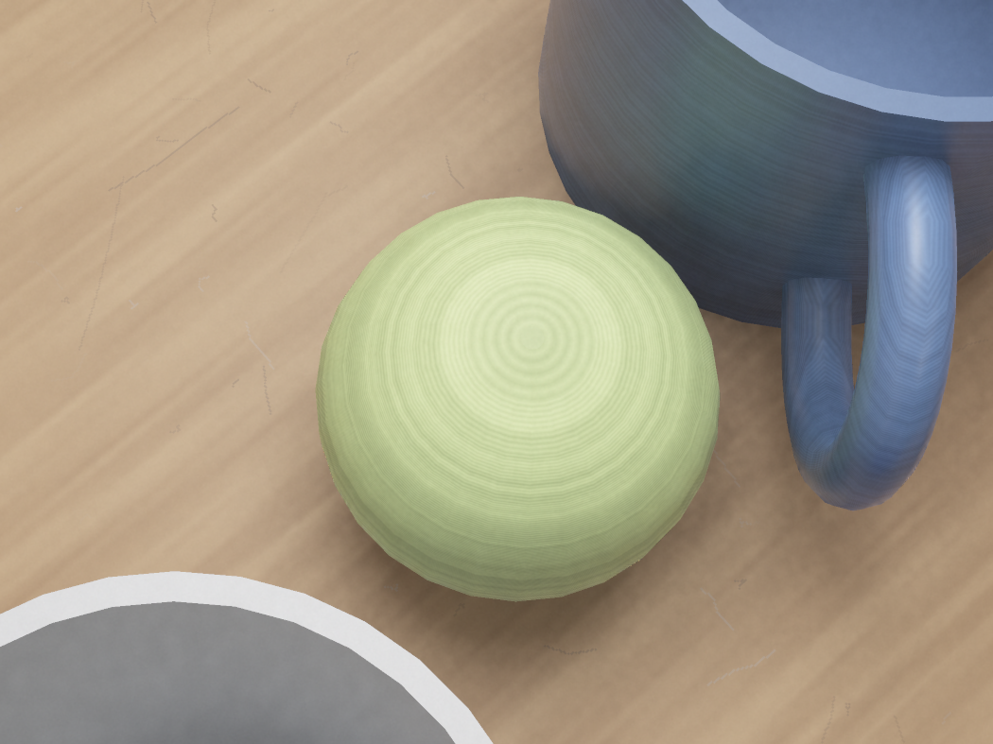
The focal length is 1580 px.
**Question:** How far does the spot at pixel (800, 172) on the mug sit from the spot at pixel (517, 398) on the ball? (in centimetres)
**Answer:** 4.6 cm

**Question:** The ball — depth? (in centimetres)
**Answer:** 18.8 cm

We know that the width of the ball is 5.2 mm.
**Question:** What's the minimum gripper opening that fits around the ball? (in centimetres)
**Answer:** 5.2 mm can't be right. It looks like about 5.2 cm.

